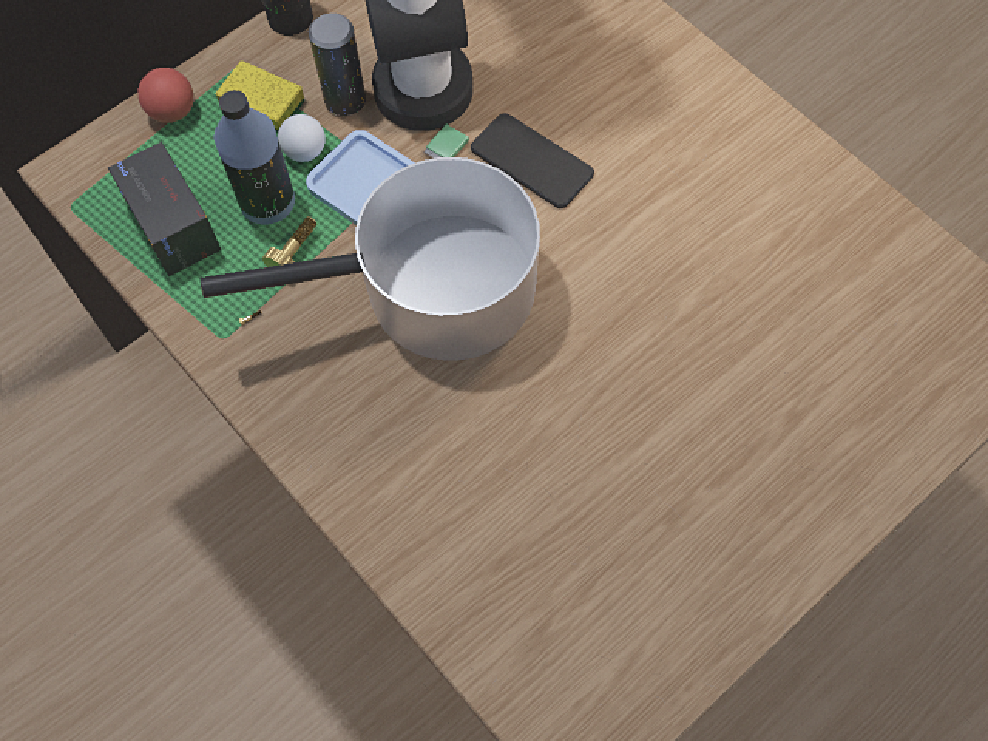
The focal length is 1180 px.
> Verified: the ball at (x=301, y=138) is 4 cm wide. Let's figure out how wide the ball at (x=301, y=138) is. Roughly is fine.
4 cm
